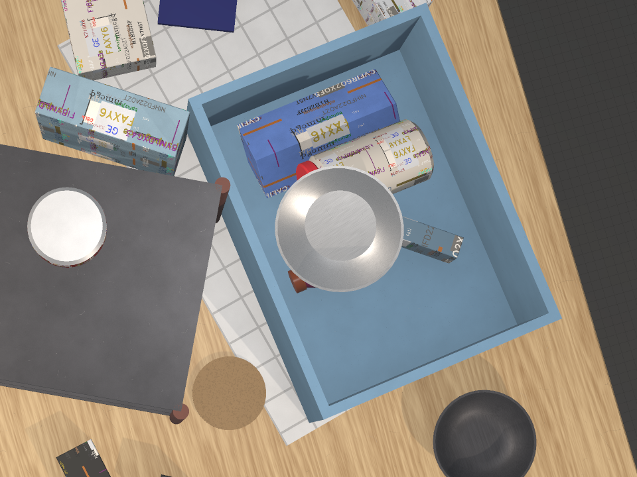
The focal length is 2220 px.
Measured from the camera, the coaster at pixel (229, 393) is 2.74 metres away.
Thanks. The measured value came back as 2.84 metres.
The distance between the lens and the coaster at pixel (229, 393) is 2.84 metres.
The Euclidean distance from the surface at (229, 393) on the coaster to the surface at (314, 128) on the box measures 0.36 metres.
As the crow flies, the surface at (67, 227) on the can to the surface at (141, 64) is 0.42 metres.
